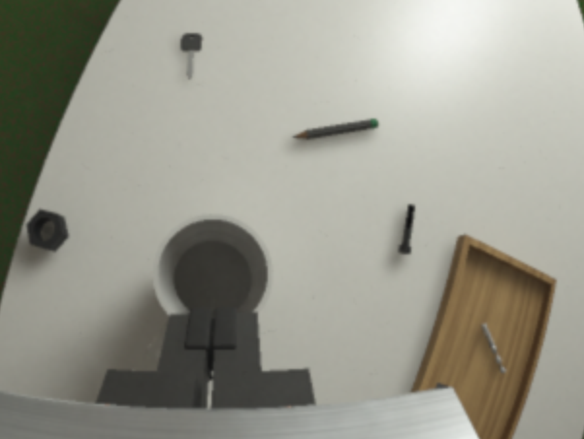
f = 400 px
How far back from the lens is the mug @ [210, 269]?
0.318 meters.
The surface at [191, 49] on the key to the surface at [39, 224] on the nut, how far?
0.219 meters.
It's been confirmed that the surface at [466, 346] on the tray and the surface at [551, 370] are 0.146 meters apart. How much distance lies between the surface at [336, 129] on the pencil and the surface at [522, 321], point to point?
0.286 meters.
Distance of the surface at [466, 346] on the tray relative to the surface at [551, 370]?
0.146 meters.
